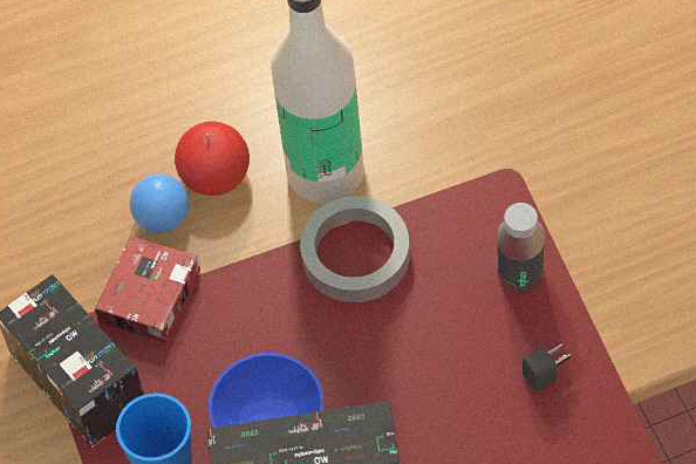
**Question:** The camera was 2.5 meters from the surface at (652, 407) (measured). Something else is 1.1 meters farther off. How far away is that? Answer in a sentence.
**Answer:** That would be 3.6 meters.

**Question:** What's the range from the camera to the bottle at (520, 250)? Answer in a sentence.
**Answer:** It's 1.87 meters away.

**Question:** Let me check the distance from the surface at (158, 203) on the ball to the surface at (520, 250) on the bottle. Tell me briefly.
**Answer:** 0.29 meters

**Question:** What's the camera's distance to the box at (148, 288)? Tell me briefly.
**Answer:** Depth: 1.92 meters.

